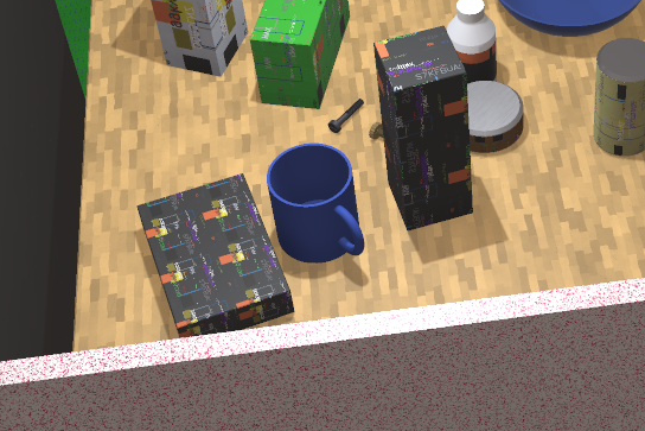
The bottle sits 1.65 m from the camera.
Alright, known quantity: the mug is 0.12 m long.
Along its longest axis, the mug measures 0.12 m.
